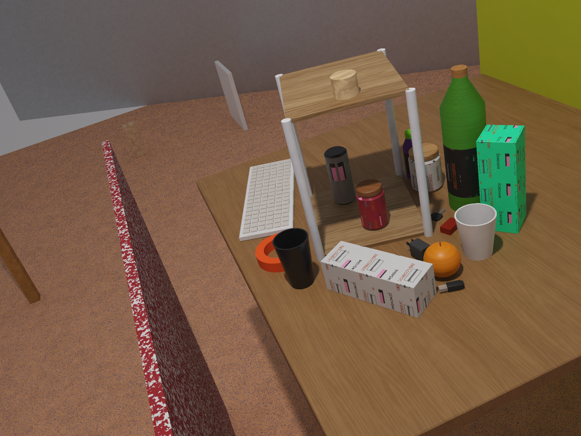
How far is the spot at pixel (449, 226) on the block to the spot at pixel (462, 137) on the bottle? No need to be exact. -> around 0.18 m
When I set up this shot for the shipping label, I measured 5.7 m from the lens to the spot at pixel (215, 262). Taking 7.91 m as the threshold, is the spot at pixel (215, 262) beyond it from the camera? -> no
